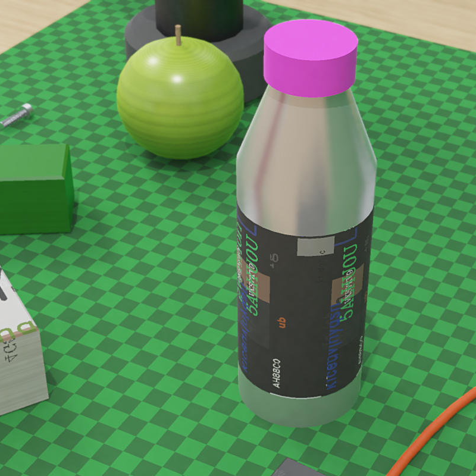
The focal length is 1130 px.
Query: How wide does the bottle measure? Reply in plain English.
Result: I'd estimate 4.7 centimetres.
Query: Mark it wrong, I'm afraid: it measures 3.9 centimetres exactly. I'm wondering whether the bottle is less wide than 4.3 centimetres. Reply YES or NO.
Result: YES
